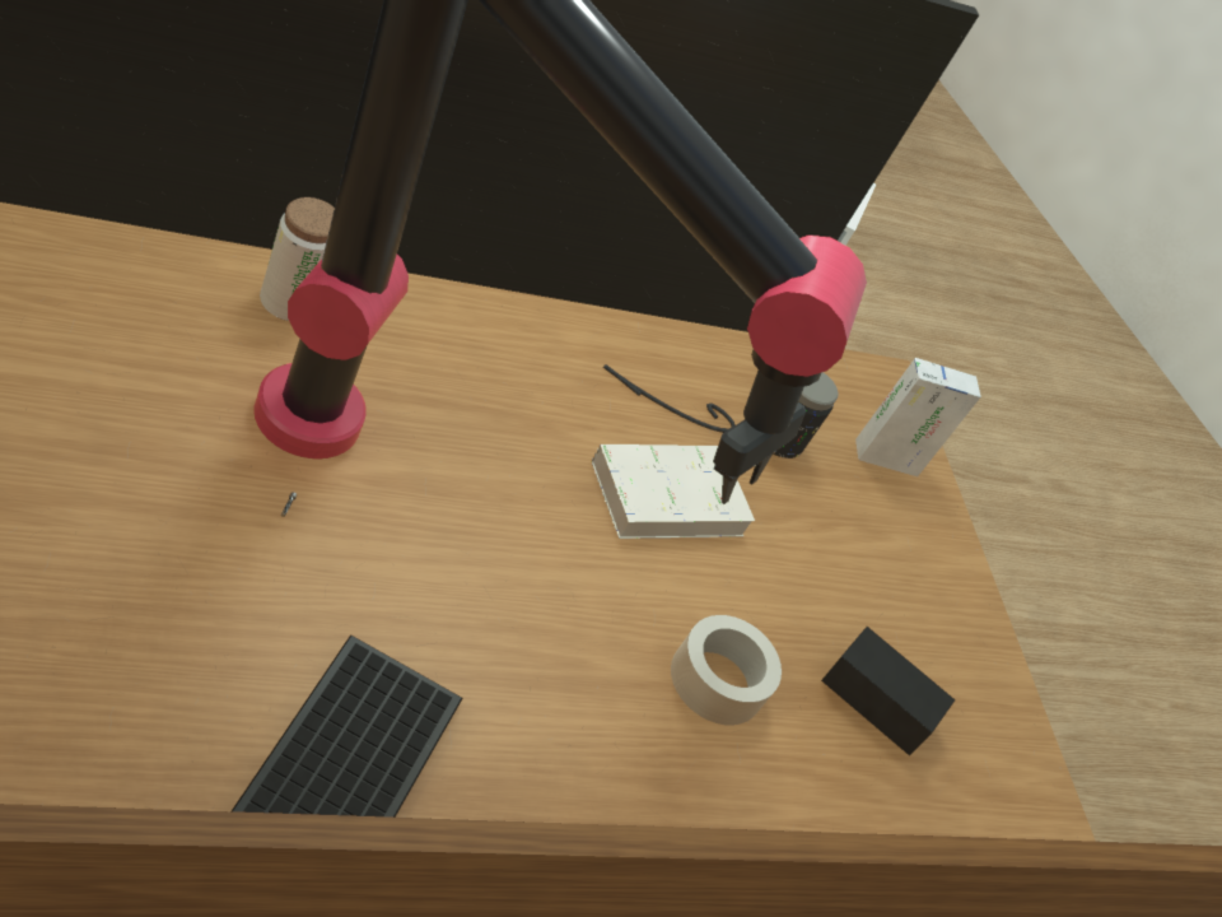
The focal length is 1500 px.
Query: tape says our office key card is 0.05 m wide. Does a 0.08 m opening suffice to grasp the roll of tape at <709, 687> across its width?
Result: no
